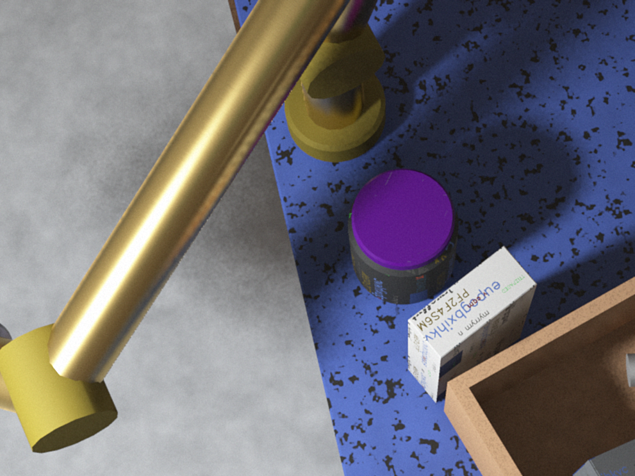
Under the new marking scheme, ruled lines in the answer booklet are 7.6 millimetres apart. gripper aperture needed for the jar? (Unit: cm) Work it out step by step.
Distance: about 117.5 cm
Endpoints: (349, 236), (457, 236)
Span in pixels = 457 - 349 = 108 px
Focal length: about 1470 px
Physical span = distance * span in pixels / focal length = 117.5 * 108 / 1470 = 8.6 cm
